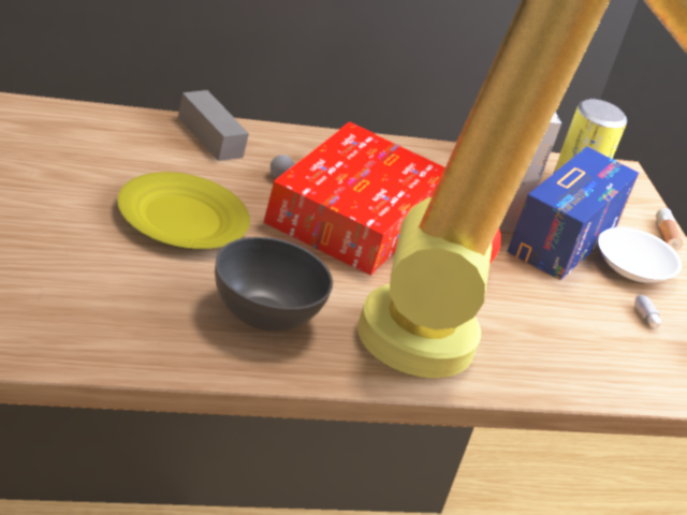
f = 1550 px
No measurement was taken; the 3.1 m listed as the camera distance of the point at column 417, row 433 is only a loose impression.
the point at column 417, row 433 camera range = 2.7 m.
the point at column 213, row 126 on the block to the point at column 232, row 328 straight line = 0.36 m.
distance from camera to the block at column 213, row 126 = 1.92 m.
